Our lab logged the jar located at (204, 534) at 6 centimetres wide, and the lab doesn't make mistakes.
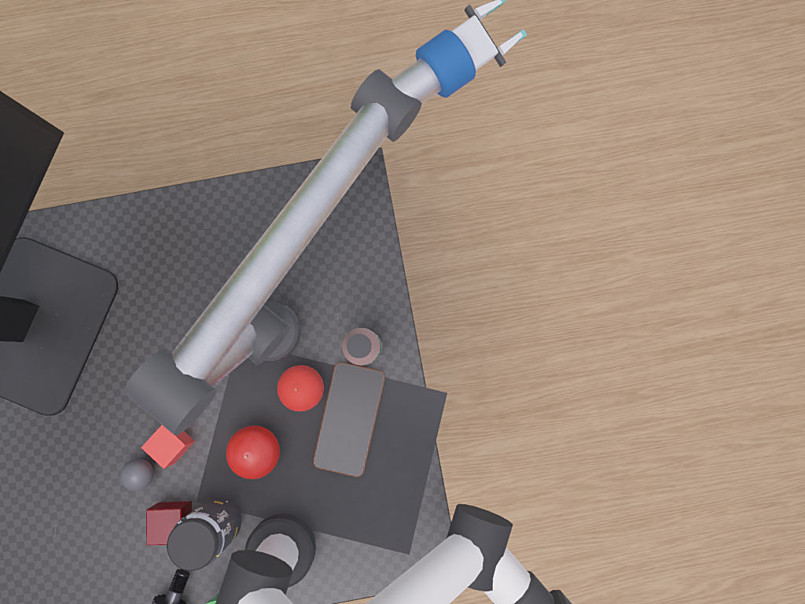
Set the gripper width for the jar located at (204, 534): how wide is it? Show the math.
Physical size ≈ 6.0 cm (given)
There's nothing to calculate: the width is 6.0 cm.
